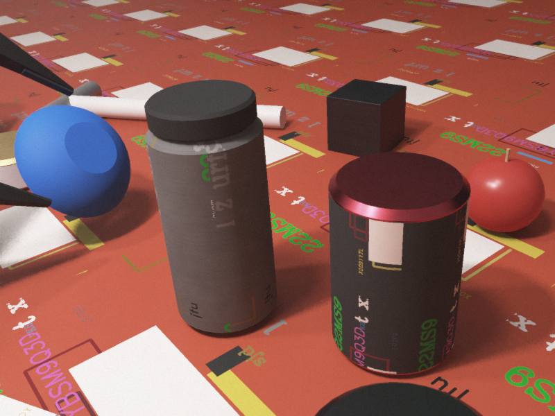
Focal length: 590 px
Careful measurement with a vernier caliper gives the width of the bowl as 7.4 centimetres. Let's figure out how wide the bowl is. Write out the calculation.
Actual size: about 7.4 cm (given)
There's nothing to calculate: the width is 7.4 cm.
